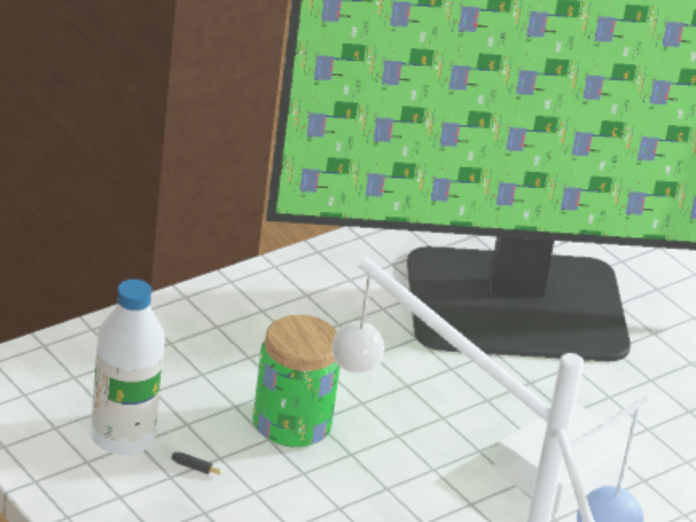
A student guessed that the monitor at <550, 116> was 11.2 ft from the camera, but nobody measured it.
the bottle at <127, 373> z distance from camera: 7.5 ft.
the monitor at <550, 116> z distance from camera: 8.1 ft.
